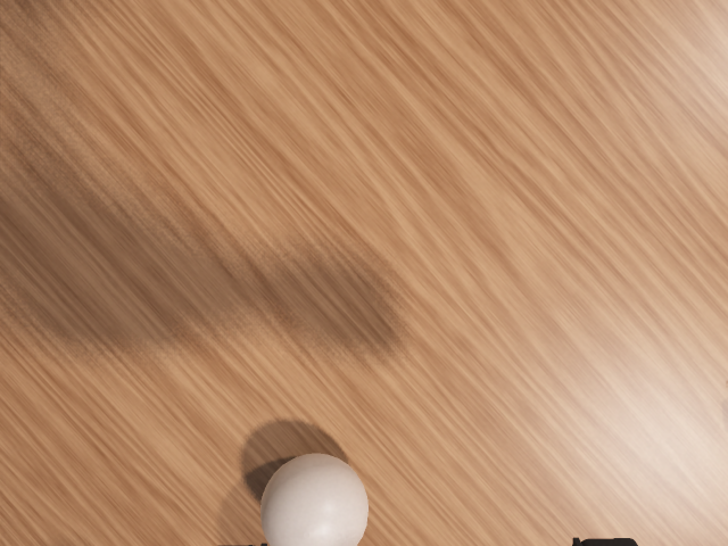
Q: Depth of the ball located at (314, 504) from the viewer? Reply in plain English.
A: Approximately 0.213 m.
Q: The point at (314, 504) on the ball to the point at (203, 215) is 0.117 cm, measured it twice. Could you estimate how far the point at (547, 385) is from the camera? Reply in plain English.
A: About 0.243 m from the camera.
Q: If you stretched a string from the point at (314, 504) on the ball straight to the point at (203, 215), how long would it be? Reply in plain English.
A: About 0.117 m, going by the photo. Is 0.117 cm a typo?
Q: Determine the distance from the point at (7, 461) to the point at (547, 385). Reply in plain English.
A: About 0.222 m.
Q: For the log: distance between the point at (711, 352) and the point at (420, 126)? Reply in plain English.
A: It comes to 0.141 m.
